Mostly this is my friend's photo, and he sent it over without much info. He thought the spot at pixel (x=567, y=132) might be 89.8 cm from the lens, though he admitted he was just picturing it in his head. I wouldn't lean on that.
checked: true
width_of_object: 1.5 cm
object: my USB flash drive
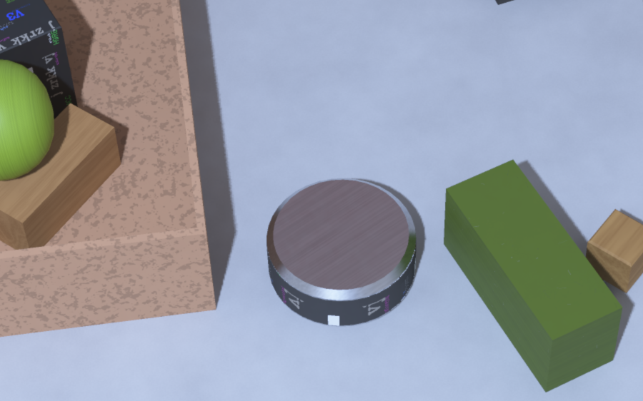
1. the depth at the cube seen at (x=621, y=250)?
107.1 cm.
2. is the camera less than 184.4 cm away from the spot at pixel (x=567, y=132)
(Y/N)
Y.
